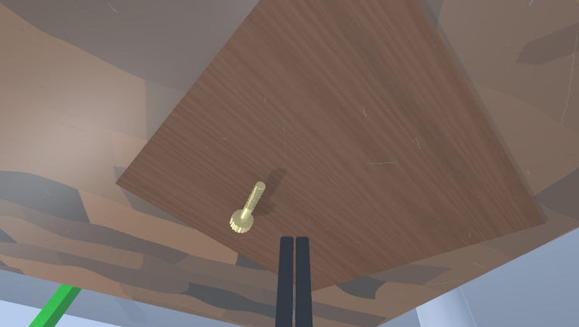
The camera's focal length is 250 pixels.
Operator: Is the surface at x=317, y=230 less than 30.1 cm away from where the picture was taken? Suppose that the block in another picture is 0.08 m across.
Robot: yes
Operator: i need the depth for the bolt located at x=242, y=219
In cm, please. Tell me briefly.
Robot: Close to 21 cm.
